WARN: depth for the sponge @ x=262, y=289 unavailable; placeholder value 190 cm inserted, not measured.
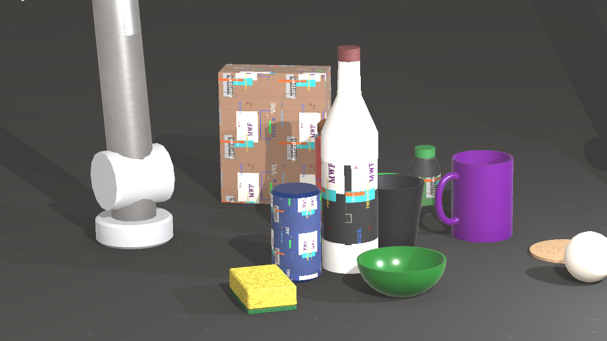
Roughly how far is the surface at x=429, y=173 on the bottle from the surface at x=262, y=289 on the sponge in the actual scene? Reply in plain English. The direct distance between the surface at x=429, y=173 on the bottle and the surface at x=262, y=289 on the sponge works out to 50 cm.
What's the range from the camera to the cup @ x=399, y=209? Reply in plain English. Seen from the camera, the cup @ x=399, y=209 lies at a depth of 272 cm.
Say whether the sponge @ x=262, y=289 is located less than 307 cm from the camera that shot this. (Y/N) Y
